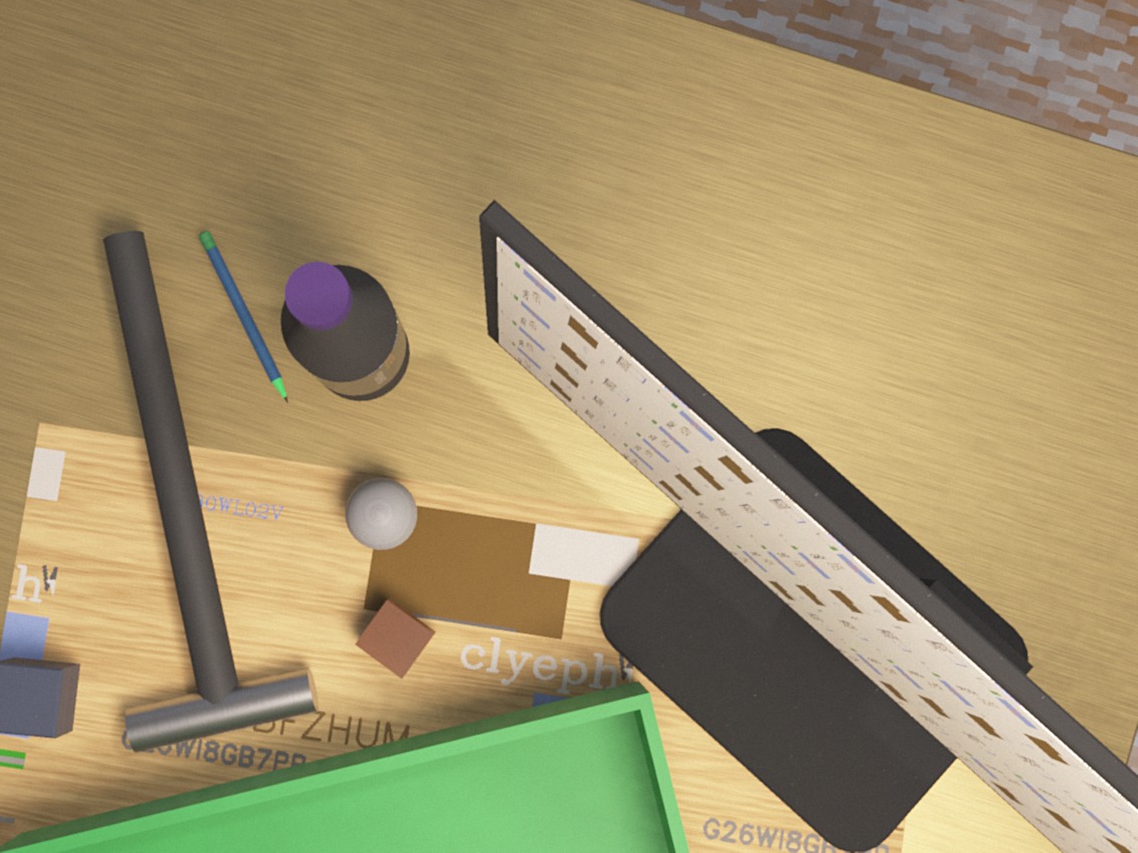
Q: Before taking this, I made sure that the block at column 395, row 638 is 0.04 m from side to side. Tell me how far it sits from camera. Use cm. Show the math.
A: Real span ≈ 4.0 cm (as stated)
Opposite edges: (371, 621), (418, 655)
Apparent span = √((418 - 371)² + (655 - 621)²) = 58 px
Focal length ≈ 1590 px
Depth = focal length · real span / apparent span = 1590 · 4.0 / 58 = 109.7 cm
